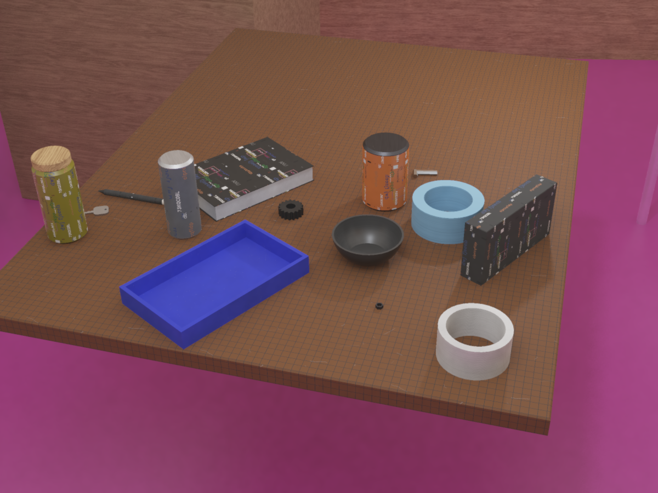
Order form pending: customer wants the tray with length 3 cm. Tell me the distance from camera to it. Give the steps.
True size ≈ 24.1 cm
Edges: (146, 320), (288, 244)
Size in pixels = √((288 - 146)² + (320 - 244)²) = 161 px
Focal length ≈ 890 px
Distance from the camera = focal length × true size / size in pixels = 890 × 24.1 / 161 = 133.2 cm
